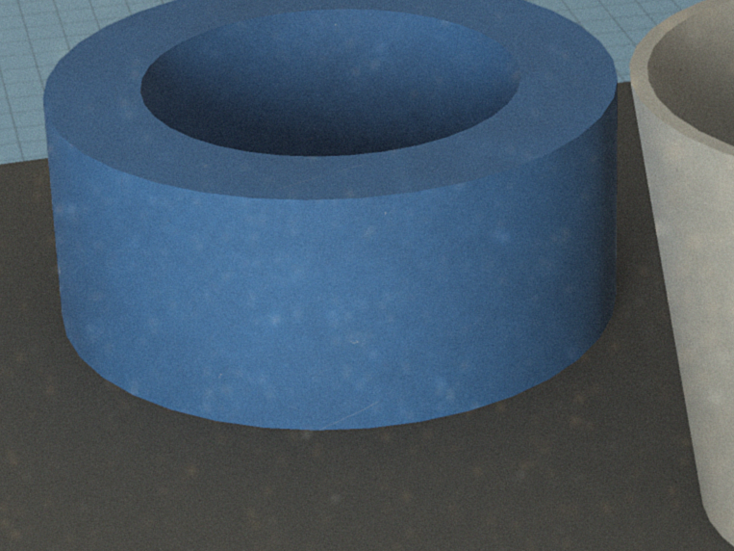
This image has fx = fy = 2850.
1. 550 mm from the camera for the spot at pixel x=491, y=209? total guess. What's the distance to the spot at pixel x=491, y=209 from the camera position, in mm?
Around 529 mm
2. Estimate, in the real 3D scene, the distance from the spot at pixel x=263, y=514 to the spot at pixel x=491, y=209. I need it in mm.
Around 71 mm
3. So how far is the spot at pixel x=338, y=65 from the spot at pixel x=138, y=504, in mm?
Around 130 mm
